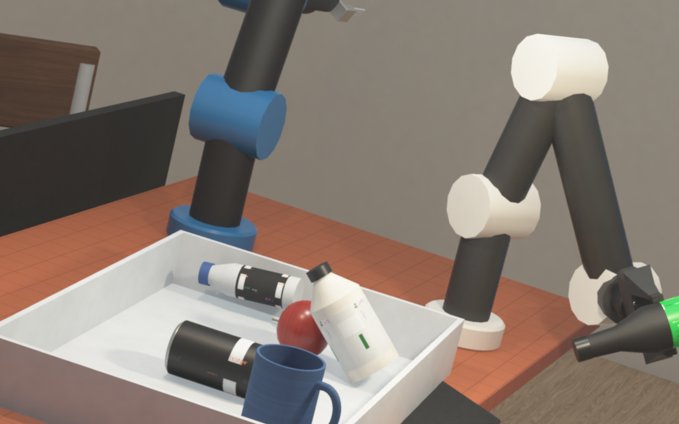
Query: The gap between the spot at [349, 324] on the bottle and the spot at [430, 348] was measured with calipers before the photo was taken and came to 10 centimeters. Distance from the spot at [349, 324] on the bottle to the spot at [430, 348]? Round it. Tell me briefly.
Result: Straight line: 10 centimeters.
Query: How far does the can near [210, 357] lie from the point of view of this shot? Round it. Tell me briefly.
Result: 244 centimeters from the camera.
